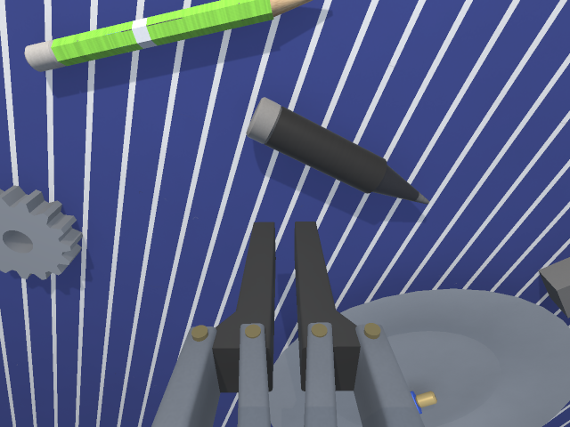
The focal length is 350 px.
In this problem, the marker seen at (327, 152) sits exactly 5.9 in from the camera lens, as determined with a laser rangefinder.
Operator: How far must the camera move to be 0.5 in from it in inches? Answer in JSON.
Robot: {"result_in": 5.4}
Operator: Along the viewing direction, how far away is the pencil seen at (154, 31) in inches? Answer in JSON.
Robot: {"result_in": 5.2}
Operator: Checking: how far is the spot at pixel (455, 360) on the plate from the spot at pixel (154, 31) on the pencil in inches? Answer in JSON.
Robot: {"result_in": 10.6}
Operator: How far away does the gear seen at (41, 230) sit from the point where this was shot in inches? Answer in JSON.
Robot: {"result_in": 7}
